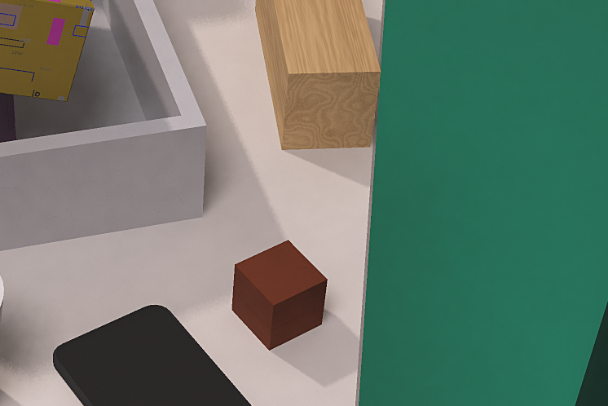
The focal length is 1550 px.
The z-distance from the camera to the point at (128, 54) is 105 cm.
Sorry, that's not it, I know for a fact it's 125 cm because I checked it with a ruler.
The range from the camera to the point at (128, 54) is 125 cm.
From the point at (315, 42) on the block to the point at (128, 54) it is 16 cm.
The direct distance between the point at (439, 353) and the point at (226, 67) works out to 98 cm.
